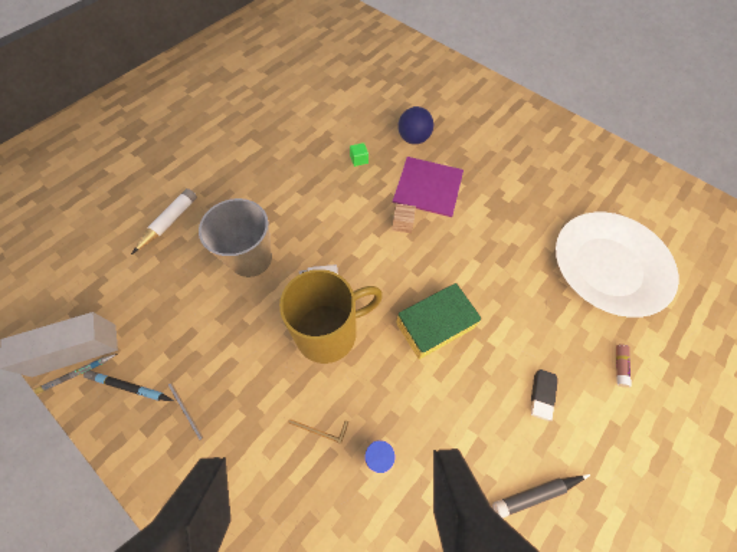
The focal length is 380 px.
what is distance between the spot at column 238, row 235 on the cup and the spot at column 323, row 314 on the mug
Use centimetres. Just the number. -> 16.2
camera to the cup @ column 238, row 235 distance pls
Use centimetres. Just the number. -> 52.4
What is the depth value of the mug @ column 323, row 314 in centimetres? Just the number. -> 49.5
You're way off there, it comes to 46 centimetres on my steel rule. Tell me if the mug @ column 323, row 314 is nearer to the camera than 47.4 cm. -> Yes
